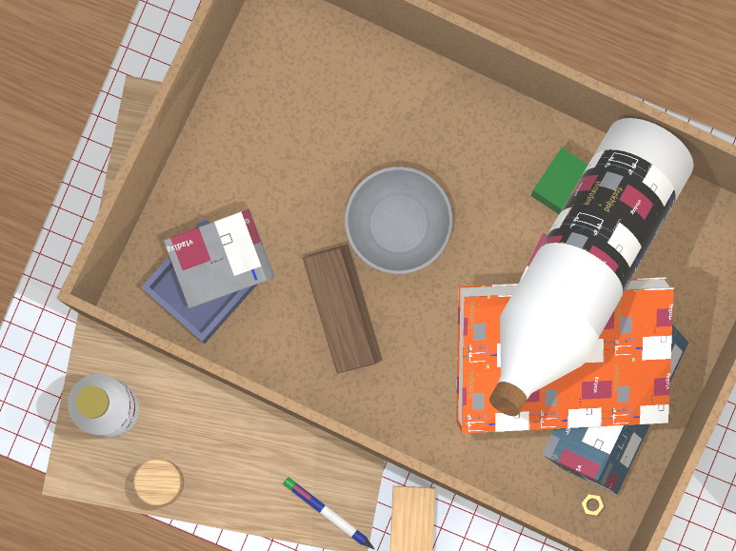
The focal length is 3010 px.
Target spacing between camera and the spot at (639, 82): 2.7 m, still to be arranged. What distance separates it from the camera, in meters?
Close to 3.6 m.
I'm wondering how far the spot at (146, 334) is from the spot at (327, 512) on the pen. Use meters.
It's about 0.3 m.
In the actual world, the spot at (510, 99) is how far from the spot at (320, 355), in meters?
Straight line: 0.3 m.
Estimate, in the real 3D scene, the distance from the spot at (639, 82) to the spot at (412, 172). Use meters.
Roughly 0.7 m.
